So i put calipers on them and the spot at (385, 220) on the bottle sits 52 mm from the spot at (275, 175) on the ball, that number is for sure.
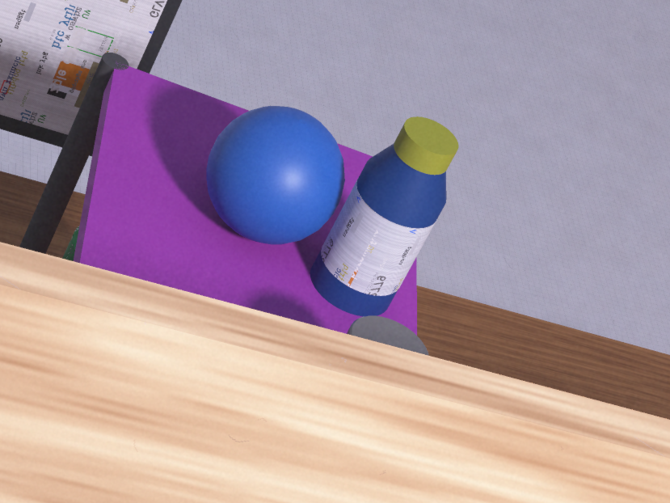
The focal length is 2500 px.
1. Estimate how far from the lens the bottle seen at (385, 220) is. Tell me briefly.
It's 1088 mm away.
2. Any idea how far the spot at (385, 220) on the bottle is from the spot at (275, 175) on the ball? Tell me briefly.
I get 52 mm.
